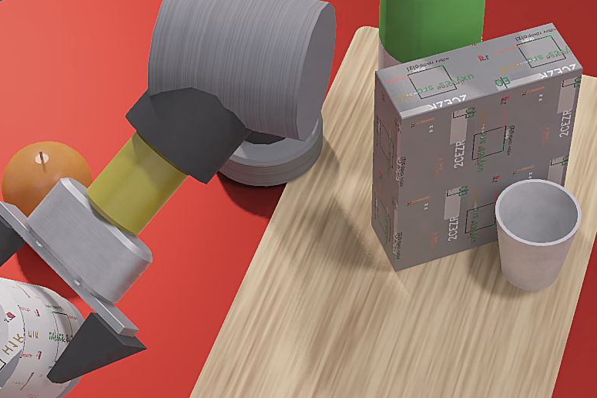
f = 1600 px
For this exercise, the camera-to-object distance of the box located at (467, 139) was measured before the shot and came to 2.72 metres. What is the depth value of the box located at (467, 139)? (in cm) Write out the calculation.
Depth = 272.0 cm (your figure)
There's nothing to calculate: the depth is 272.0 cm.
